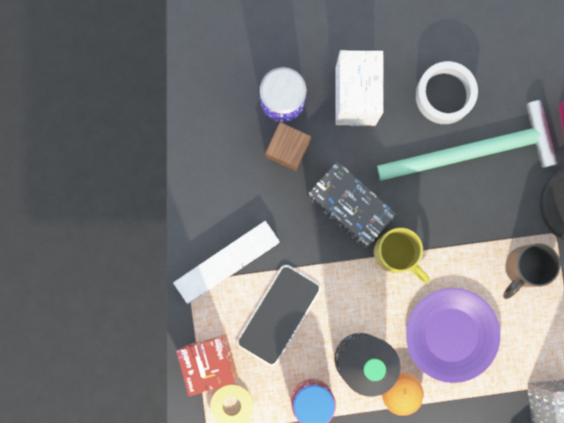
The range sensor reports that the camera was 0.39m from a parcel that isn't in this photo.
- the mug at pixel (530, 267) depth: 2.1m
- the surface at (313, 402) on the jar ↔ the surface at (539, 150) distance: 0.57m
